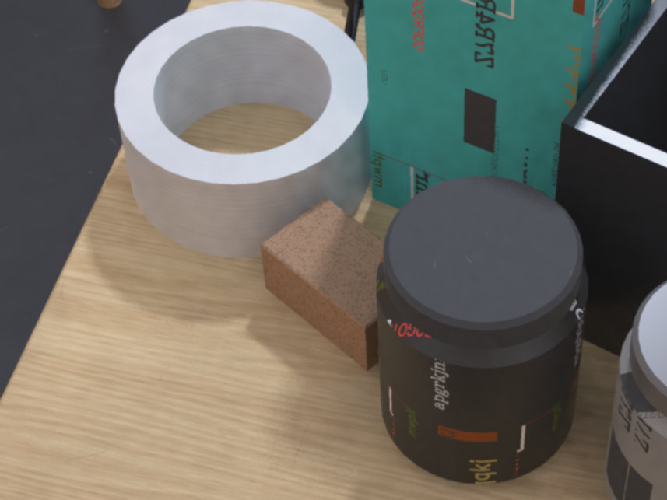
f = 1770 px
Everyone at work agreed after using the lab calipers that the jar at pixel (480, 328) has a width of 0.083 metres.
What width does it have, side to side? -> 0.083 metres
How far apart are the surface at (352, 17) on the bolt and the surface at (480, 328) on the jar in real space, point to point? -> 0.307 metres
